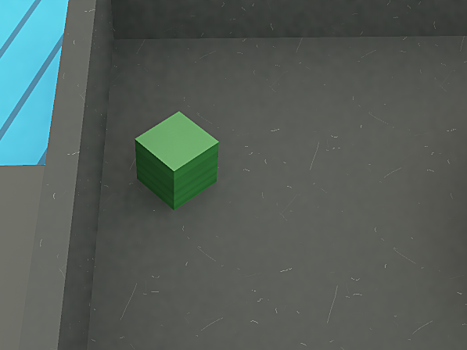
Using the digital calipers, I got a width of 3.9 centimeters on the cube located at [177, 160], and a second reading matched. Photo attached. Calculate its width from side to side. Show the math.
True span = 3.9 cm (as stated)
No estimate is needed, so the answer is 3.9 cm.
